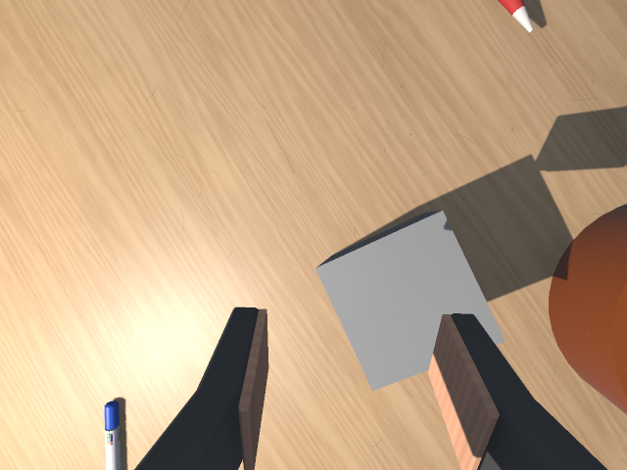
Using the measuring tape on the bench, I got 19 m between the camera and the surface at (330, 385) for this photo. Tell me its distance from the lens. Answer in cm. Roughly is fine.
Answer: That 19 m doesn't fit this picture. I'd estimate 19 cm.
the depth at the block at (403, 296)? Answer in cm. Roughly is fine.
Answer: 13 cm
